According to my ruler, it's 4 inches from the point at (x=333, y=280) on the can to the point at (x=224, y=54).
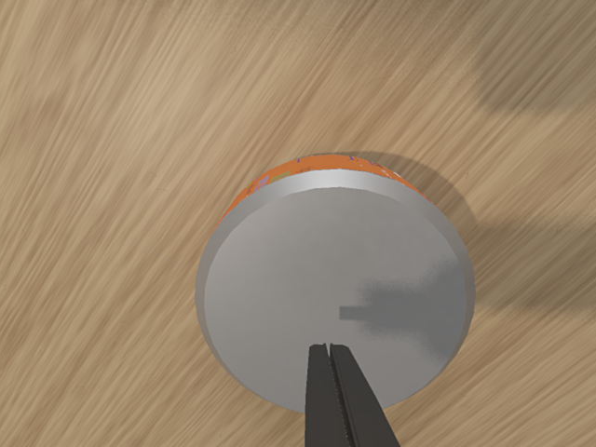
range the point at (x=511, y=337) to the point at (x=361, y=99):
5.4 inches.
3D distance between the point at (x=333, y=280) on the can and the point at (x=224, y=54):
4 inches.
